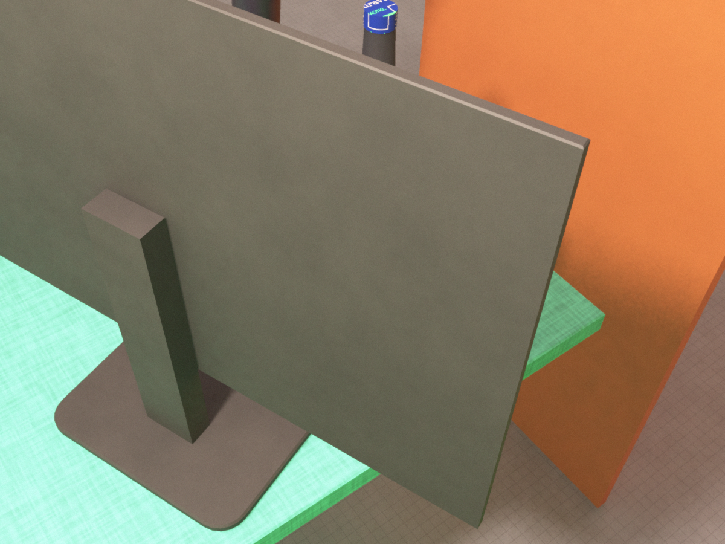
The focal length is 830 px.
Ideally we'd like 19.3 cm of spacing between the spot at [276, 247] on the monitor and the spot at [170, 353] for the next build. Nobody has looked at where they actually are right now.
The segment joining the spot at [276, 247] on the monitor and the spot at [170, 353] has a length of 18.5 cm.
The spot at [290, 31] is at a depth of 40.4 cm.
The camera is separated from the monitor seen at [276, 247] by 52.5 cm.
